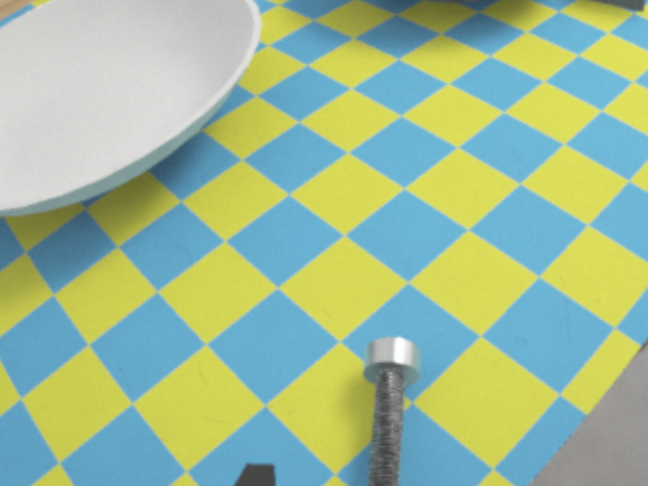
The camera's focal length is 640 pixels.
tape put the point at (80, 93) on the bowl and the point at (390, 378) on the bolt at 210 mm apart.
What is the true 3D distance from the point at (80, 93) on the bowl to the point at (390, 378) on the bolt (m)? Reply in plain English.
0.21 m
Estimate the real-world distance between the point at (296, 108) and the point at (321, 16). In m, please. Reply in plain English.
0.076 m
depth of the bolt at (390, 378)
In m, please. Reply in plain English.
It's 0.161 m away.
